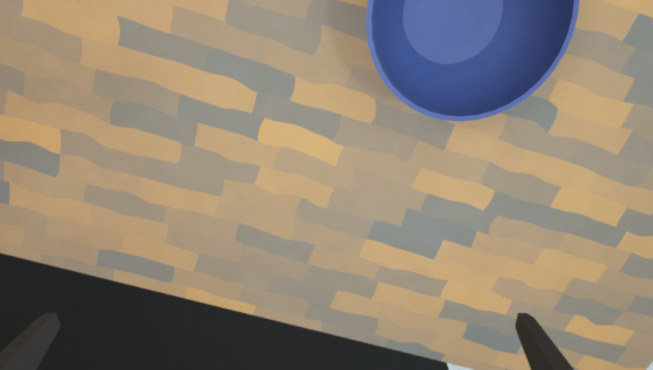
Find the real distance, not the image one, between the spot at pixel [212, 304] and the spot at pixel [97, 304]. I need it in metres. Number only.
0.374

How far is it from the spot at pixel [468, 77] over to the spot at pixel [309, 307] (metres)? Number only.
0.218

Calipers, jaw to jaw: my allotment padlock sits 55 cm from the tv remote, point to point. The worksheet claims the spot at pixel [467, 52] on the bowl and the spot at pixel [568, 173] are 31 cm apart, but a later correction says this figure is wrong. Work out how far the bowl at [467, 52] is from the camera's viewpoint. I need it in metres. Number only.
0.301

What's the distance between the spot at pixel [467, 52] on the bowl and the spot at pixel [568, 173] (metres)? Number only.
0.122

